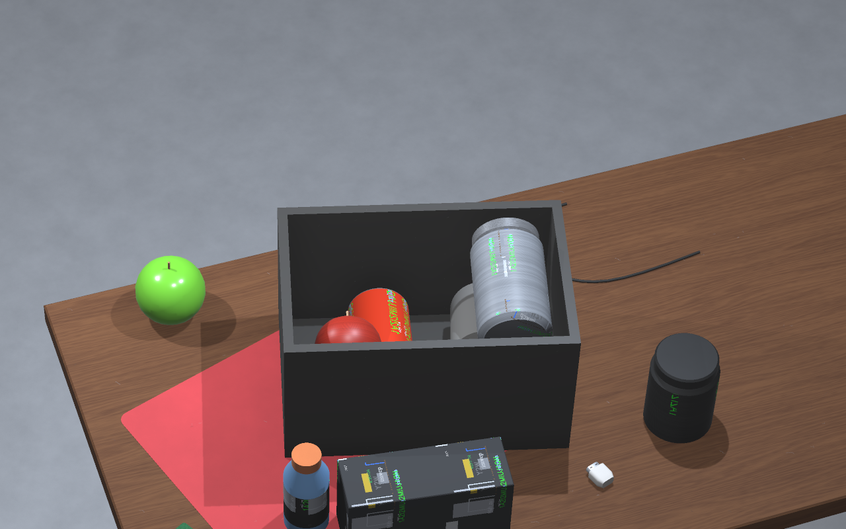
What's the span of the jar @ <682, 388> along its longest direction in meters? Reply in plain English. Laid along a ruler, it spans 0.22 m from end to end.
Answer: Along its longest axis, the jar @ <682, 388> measures 0.22 m.
